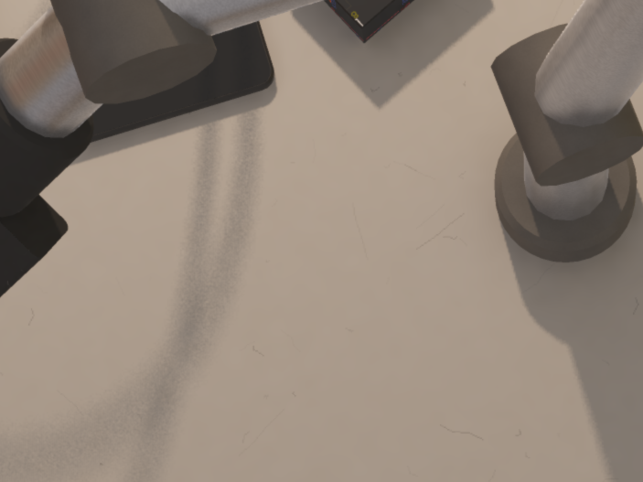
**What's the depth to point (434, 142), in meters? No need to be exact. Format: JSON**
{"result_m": 2}

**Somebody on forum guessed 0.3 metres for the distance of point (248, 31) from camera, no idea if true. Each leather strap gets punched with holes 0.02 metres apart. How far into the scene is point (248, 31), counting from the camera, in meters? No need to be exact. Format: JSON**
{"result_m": 2}

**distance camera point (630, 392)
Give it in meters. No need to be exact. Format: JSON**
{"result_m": 2}

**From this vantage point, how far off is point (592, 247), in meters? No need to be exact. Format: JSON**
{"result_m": 1.9}

